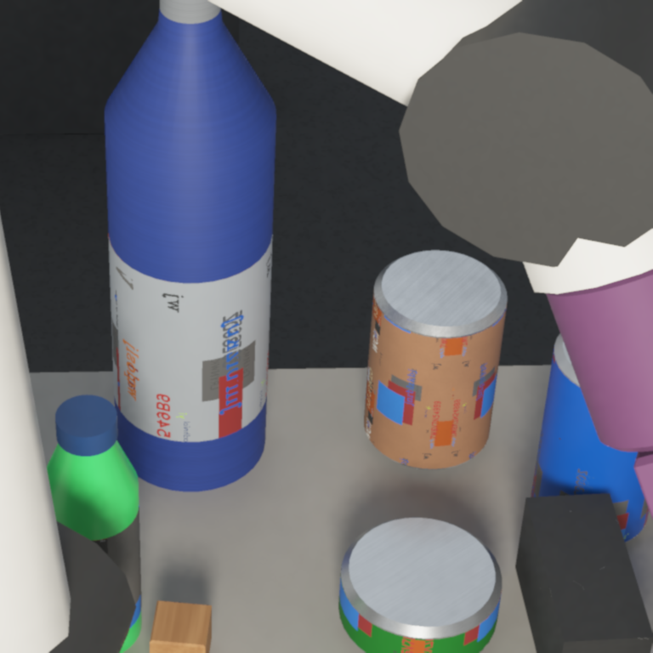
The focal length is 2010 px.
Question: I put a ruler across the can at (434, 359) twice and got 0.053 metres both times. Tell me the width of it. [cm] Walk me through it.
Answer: True span ≈ 5.3 cm, as given
Answer: 5.3 cm
